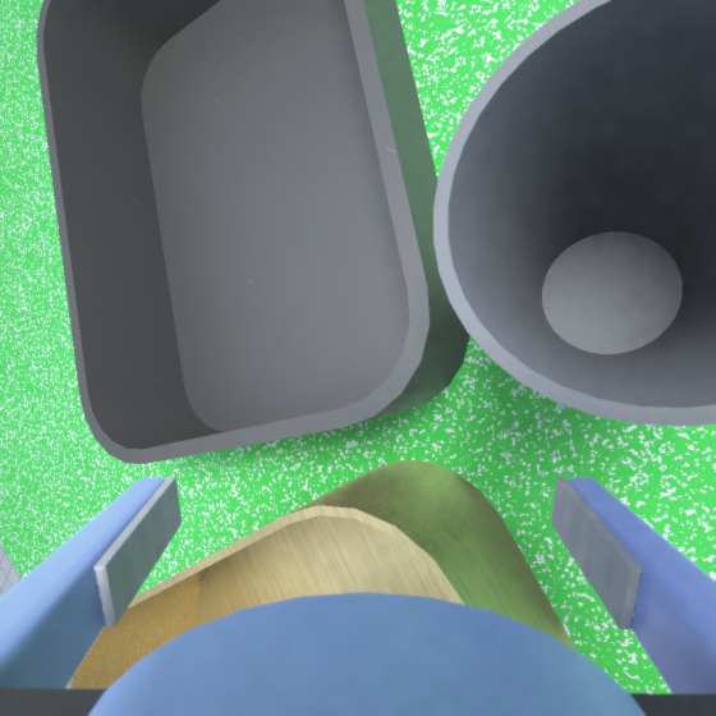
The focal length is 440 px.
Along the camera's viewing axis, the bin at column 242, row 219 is 25.4 cm out.
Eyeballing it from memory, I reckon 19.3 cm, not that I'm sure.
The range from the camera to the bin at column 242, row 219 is 25.4 cm.
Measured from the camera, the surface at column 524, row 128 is 9.9 cm away.
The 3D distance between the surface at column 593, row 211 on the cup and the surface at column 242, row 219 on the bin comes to 18.2 cm.
